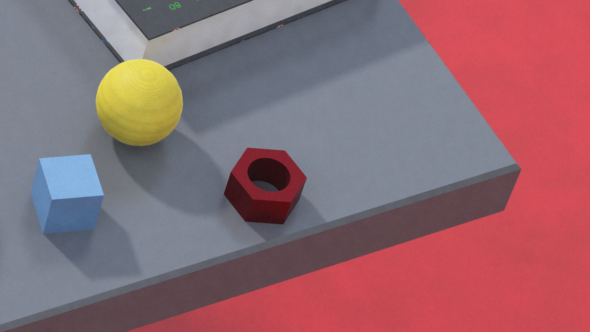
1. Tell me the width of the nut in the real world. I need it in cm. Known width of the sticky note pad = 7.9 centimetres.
Approx. 2.7 centimetres.
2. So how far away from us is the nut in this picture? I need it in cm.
Approx. 122.8 centimetres.
